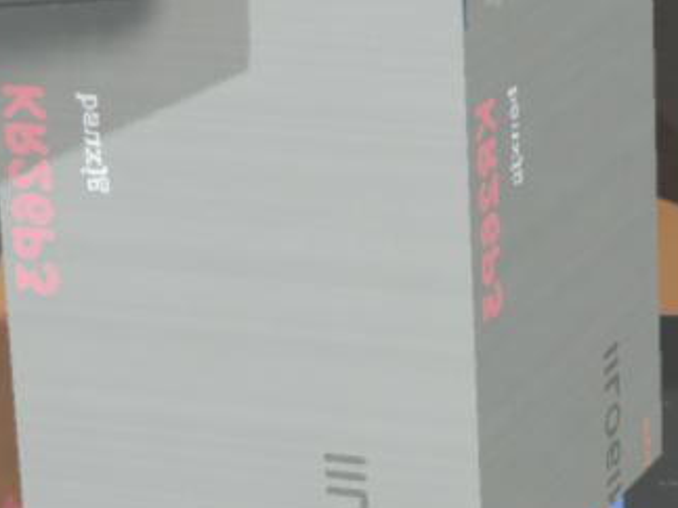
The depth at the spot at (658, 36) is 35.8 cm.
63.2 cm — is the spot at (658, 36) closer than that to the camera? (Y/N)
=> Y.
